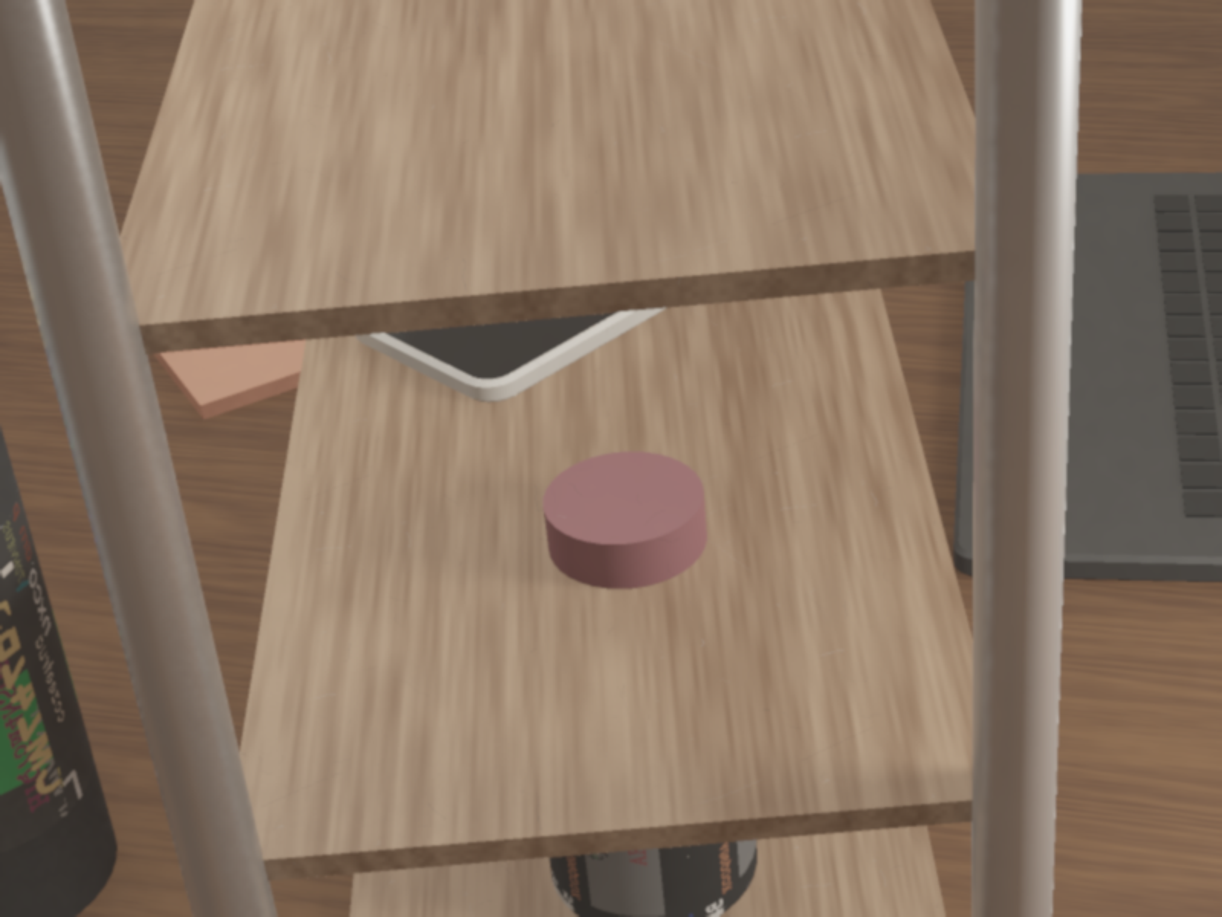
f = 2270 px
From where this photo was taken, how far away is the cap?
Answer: About 622 mm.
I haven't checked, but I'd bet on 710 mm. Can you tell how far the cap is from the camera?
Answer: About 622 mm.
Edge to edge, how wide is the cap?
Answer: About 44 mm.
